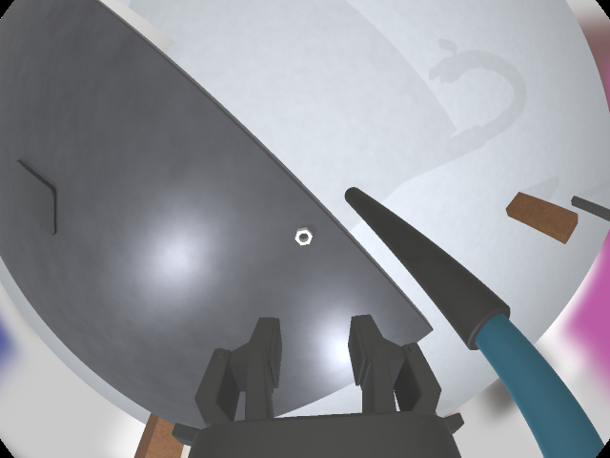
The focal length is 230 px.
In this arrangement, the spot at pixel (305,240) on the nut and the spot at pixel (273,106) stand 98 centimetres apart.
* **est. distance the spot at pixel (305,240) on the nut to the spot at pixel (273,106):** 98 centimetres
